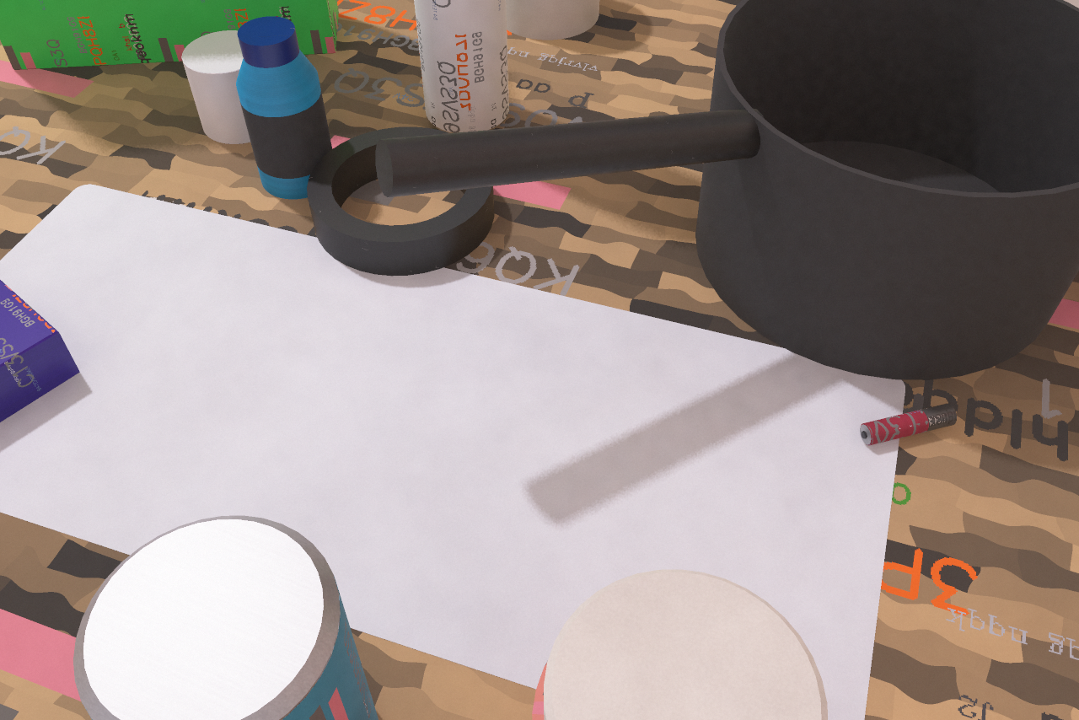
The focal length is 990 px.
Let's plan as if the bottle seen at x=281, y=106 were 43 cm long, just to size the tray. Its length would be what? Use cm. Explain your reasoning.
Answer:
Distance ≈ 55.0 cm
Edges: (261, 18), (306, 197)
Apparent size = √((306 - 261)² + (197 - 18)²) = 185 px
Physical size = distance · apparent size / focal length = 55.0 · 185 / 990 = 10.3 cm
